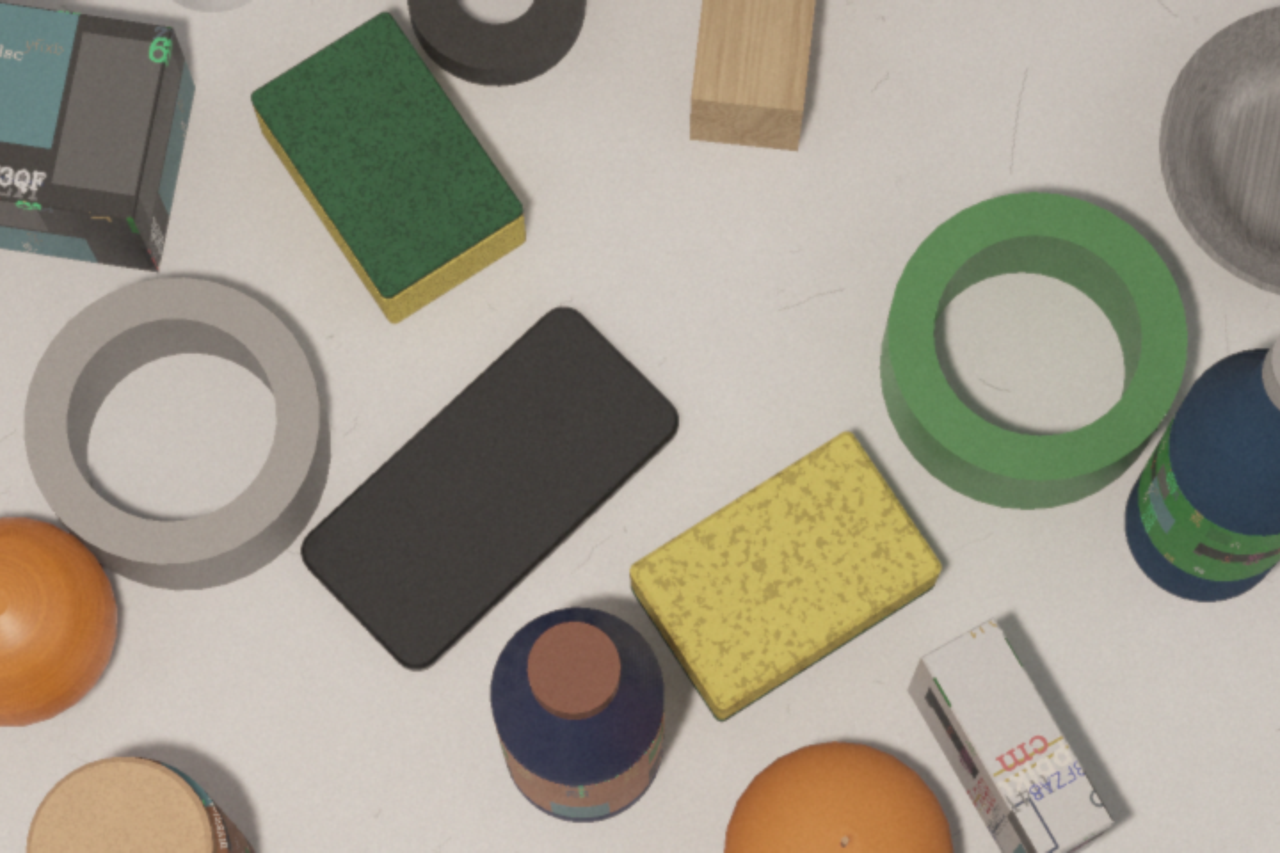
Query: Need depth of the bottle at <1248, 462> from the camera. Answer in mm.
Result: ~1121 millimeters
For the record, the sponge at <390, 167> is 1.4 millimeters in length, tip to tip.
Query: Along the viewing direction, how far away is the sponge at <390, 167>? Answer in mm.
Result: ~1277 millimeters
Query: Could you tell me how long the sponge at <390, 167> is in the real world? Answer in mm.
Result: I think there's been a mix-up: it looks like 102 millimeters, not 1.4 millimeters.
